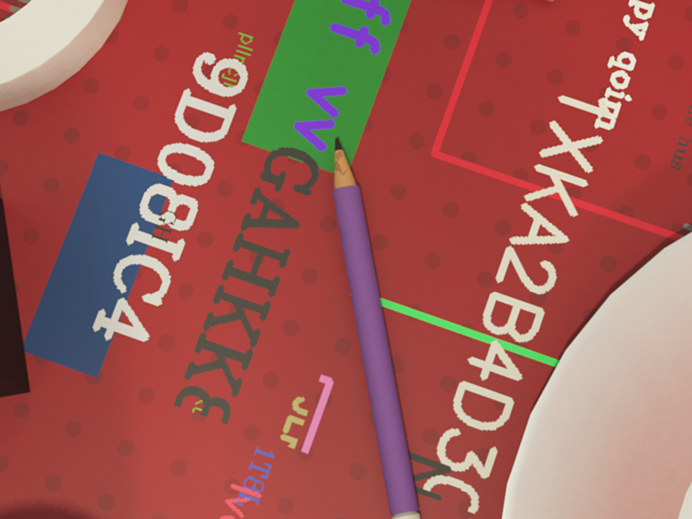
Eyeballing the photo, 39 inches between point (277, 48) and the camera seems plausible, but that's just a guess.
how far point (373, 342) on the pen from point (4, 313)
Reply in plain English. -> A straight line from point (373, 342) on the pen to point (4, 313) would be 4.2 inches long.
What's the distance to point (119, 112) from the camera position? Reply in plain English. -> Measured from the camera, point (119, 112) is 20.3 inches away.
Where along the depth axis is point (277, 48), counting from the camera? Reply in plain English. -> The camera sees point (277, 48) at a depth of 20.4 inches.
